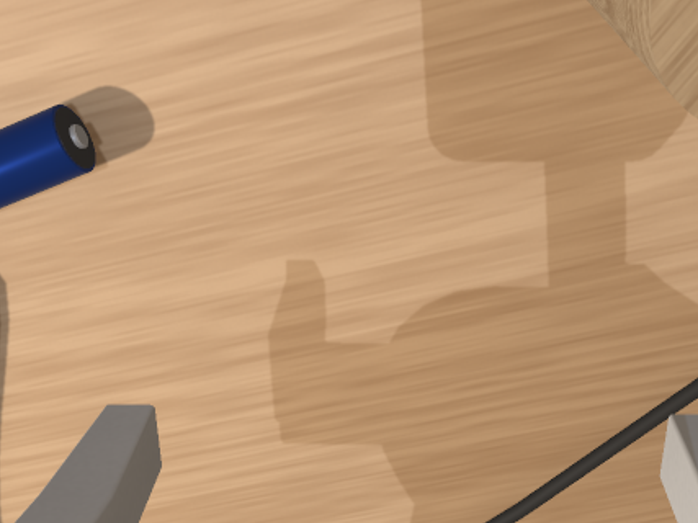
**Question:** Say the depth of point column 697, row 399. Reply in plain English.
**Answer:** Depth: 0.218 m.

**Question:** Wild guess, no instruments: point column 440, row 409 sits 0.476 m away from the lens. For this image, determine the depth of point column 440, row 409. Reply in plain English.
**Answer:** Estimated at 0.222 m.

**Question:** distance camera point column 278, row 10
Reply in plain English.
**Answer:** 0.183 m or so.

